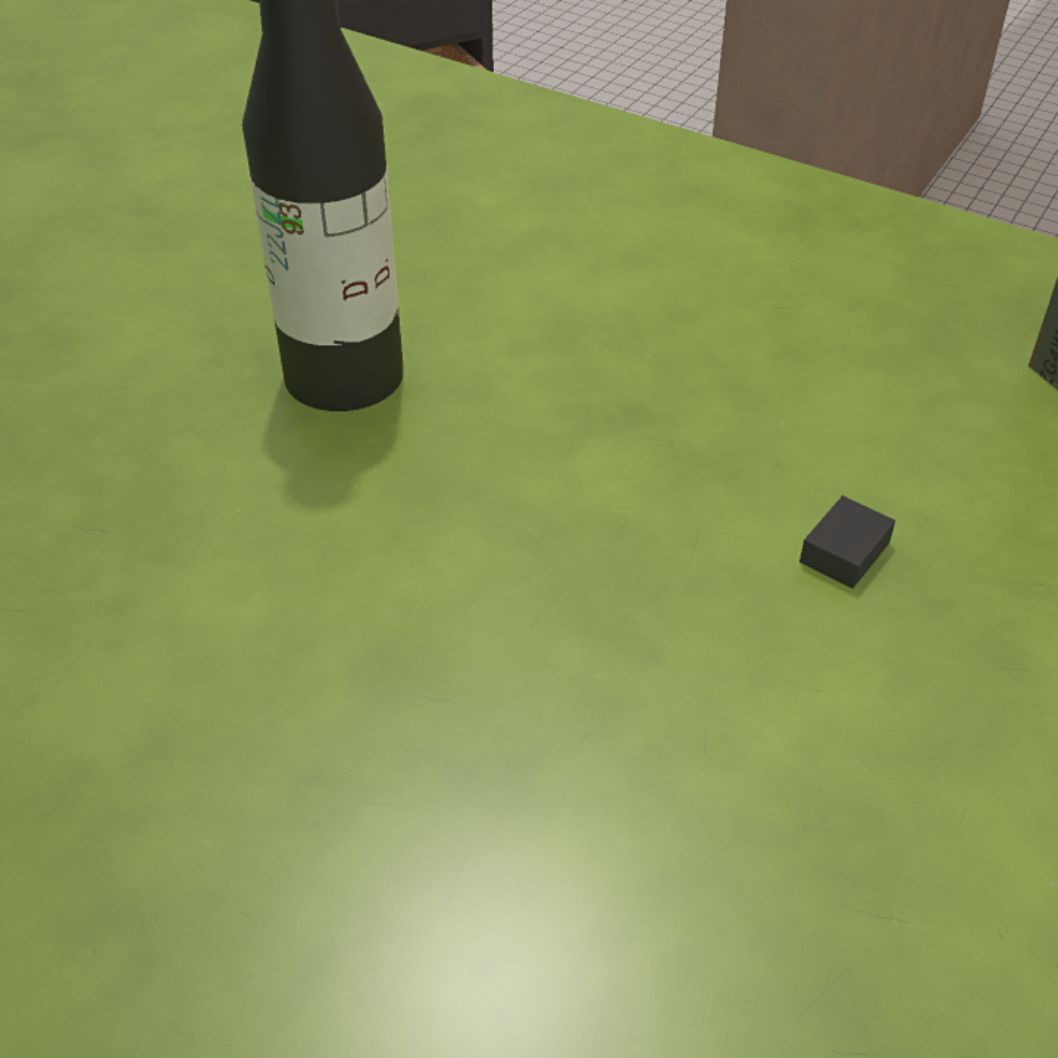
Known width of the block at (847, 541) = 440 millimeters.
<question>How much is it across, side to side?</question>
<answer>About 30 millimeters, going by the photo. Is 440 millimeters a typo?</answer>
